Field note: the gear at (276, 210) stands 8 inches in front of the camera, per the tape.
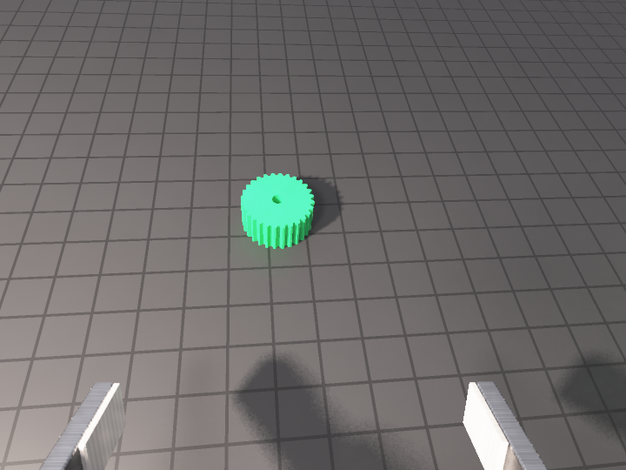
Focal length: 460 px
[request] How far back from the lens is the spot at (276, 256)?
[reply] around 8.2 inches
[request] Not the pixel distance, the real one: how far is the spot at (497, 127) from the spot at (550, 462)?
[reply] around 7.3 inches
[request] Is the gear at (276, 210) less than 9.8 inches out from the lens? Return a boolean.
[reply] true
